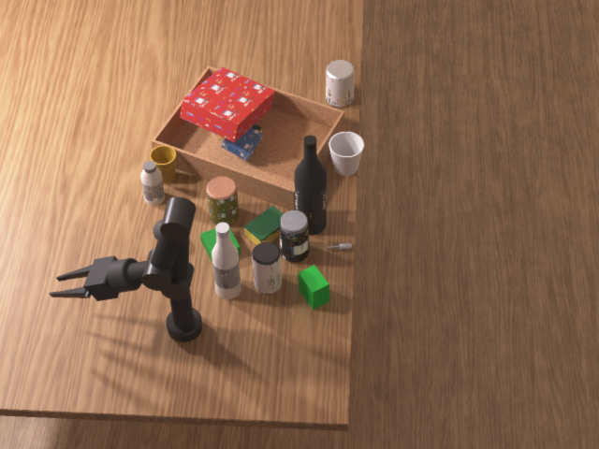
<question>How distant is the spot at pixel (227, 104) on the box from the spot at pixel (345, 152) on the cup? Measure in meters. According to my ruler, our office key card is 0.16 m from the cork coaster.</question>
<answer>0.33</answer>
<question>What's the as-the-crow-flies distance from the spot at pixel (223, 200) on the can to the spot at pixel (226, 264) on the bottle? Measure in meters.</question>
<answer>0.22</answer>
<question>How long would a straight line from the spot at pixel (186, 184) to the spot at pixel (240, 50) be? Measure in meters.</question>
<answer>0.51</answer>
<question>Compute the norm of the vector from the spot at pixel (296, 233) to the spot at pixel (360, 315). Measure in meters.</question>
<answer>1.01</answer>
